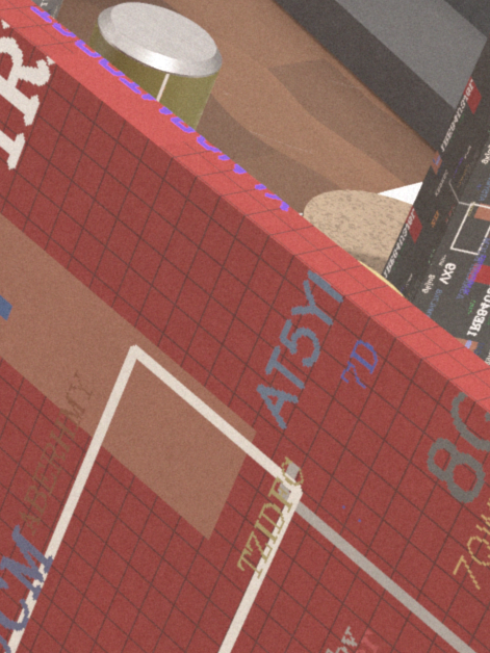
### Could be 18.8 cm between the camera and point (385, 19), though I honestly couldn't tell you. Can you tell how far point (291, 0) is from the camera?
165.3 cm.

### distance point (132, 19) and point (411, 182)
32 cm.

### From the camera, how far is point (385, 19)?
168.8 cm.

